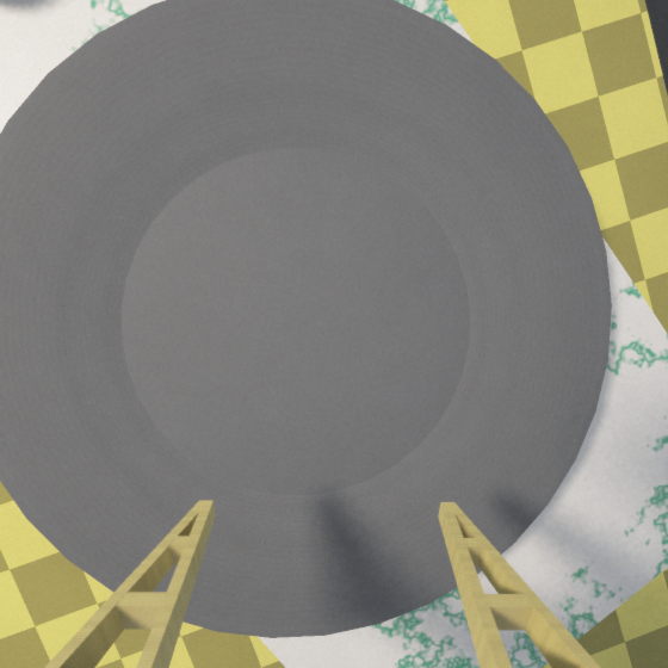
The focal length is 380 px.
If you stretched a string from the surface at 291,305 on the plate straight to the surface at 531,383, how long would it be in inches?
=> 4.3 inches
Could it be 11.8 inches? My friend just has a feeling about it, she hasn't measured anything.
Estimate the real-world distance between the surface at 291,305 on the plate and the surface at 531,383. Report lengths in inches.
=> 4.3 inches
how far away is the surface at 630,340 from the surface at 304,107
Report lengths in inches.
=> 7.2 inches
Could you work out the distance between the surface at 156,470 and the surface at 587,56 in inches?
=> 10.4 inches
